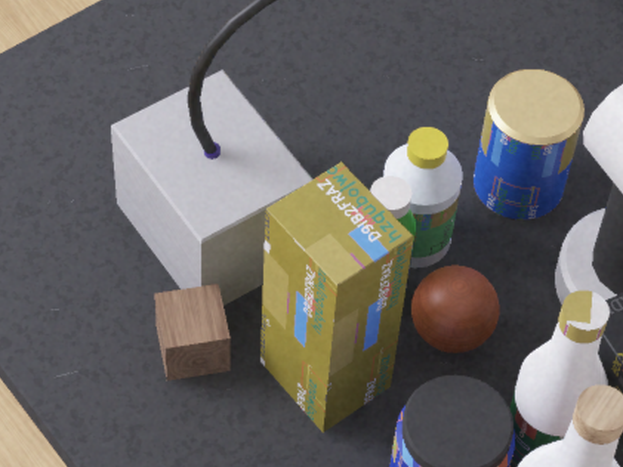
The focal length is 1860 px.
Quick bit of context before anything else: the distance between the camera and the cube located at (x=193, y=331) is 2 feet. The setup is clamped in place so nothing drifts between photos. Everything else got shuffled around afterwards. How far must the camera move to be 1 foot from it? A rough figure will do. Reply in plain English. That would be 1 foot.
